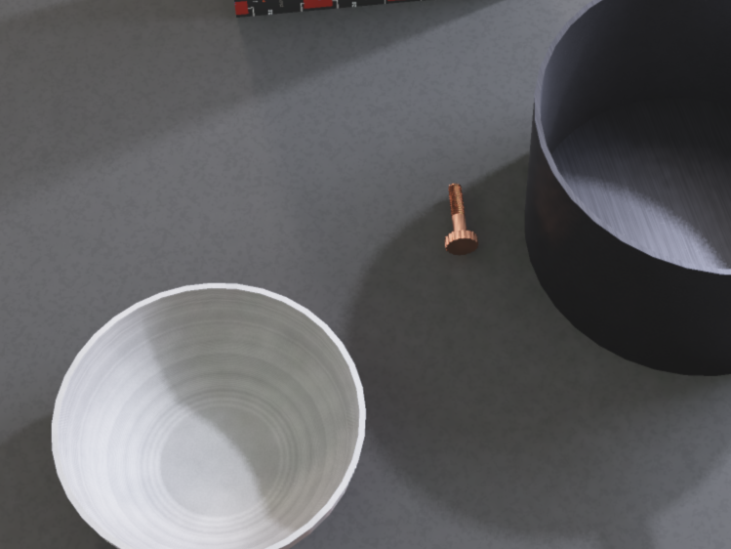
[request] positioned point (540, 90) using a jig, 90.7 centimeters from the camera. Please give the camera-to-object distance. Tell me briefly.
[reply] Relative to the camera, point (540, 90) sits at a depth of 90.7 centimeters.
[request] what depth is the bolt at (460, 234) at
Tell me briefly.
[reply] The bolt at (460, 234) is at a depth of 98.3 centimeters.
